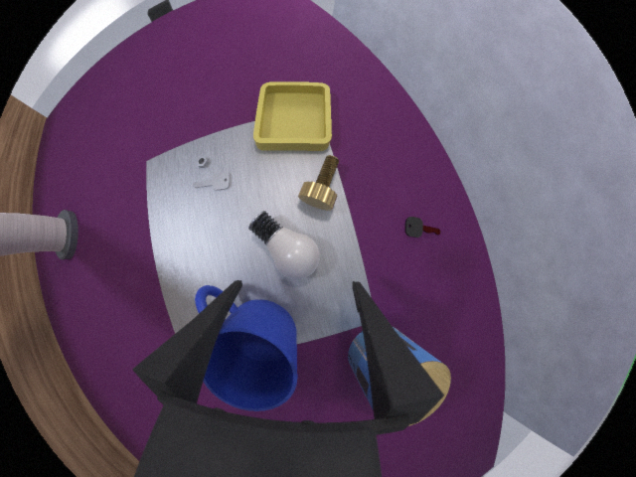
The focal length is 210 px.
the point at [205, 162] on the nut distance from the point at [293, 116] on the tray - 0.124 m.
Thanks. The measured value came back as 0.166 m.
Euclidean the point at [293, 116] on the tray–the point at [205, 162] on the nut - 0.166 m.
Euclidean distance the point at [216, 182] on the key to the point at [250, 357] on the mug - 0.282 m.
